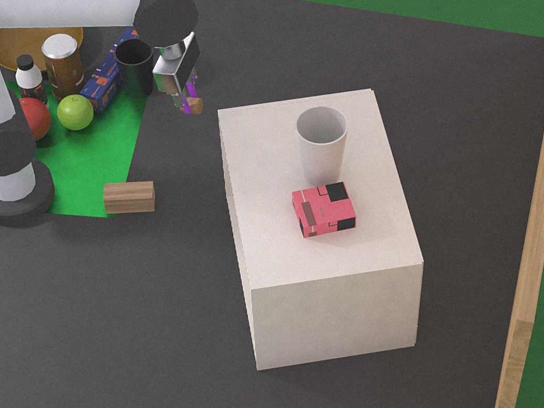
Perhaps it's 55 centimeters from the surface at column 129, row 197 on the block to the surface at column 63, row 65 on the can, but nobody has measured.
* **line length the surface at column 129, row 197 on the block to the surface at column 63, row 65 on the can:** 31 centimeters
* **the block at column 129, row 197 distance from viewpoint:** 223 centimeters
